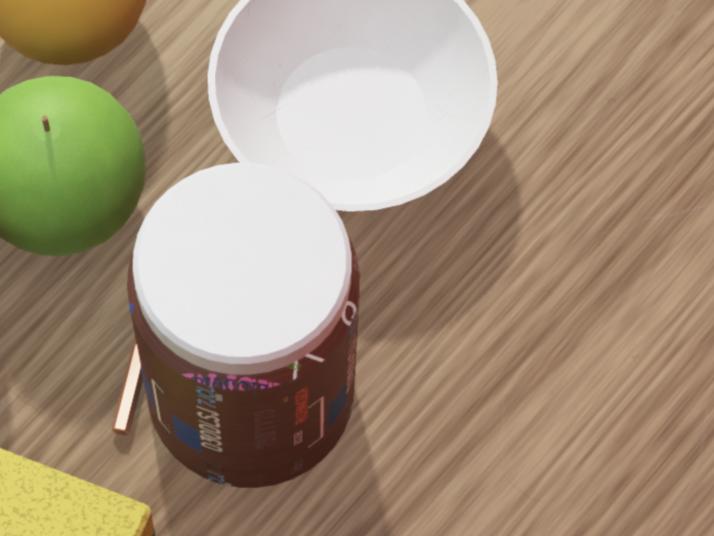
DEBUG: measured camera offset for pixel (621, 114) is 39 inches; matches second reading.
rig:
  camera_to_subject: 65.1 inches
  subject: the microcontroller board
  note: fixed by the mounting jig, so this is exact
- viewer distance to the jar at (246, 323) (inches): 31.6
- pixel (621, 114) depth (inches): 39
